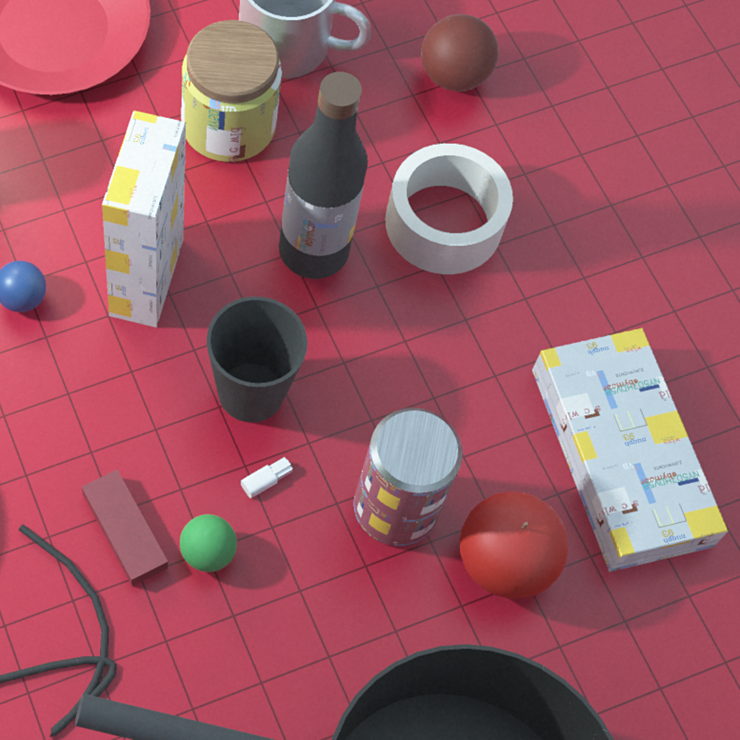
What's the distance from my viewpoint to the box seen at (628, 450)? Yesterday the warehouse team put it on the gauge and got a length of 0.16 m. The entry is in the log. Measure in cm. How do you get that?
True span: about 16.0 cm (your figure)
Opposite edges: (587, 340), (670, 556)
Span in the image = sqrt((670 - 587)^2 + (556 - 340)^2) = 231 px
Focal length: about 1630 px
Depth = focal length * true span / span in the image = 1630 * 16.0 / 231 = 112.9 cm
